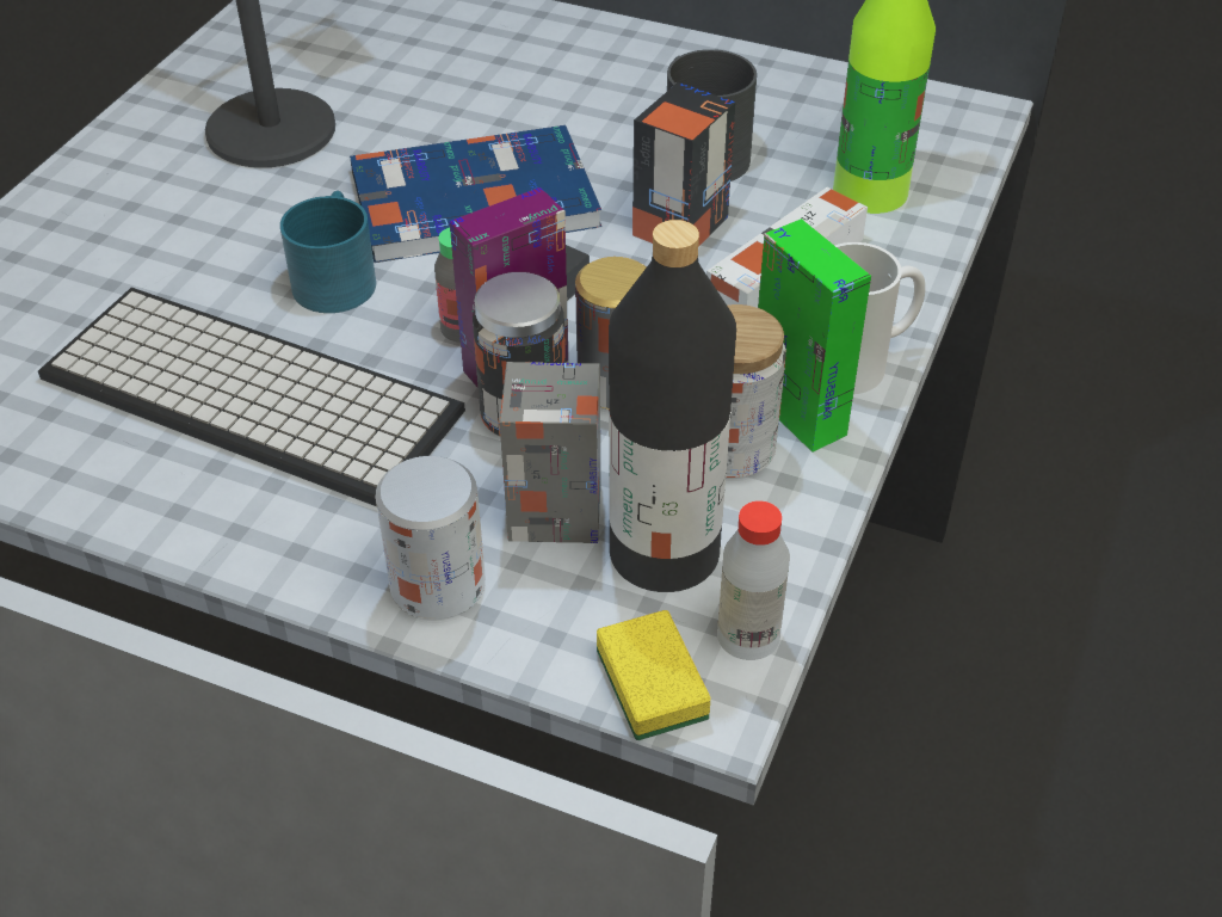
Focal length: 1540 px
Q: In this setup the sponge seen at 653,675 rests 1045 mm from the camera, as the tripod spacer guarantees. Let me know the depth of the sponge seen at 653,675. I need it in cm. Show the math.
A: Depth: about 104.5 cm (as stated)
So the depth is 104.5 cm.
